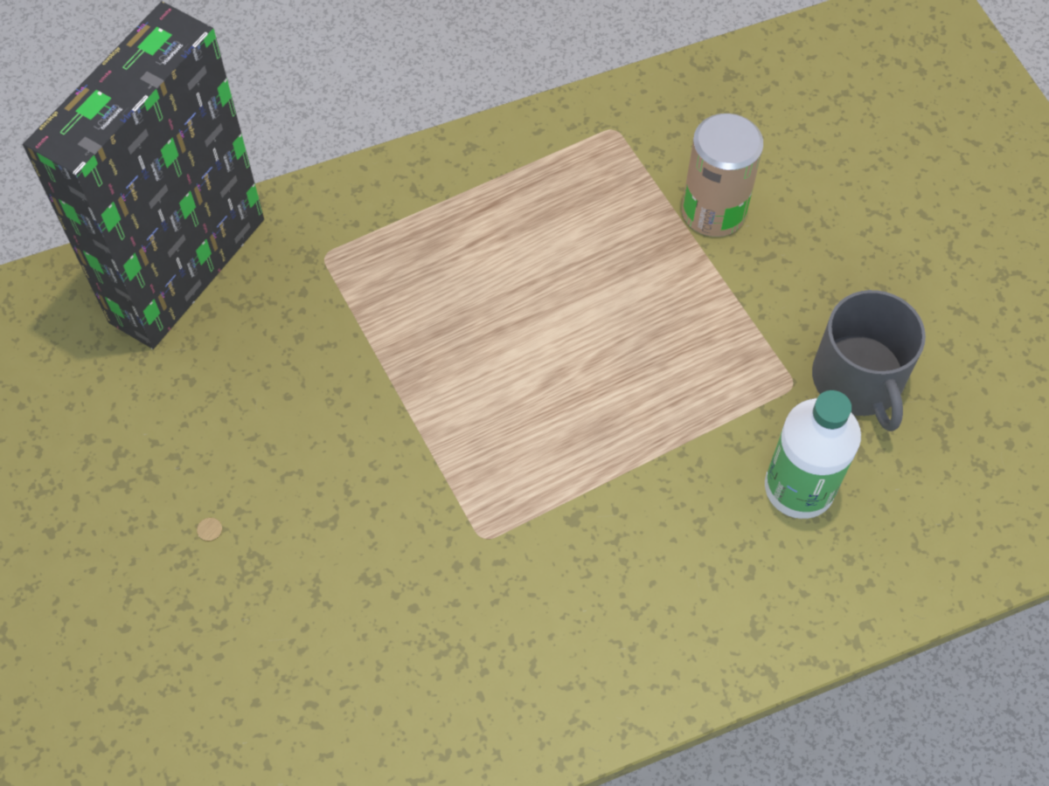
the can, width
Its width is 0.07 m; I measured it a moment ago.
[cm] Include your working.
Actual span ~ 7.0 cm (your figure)
There's nothing to calculate: the width is 7.0 cm.
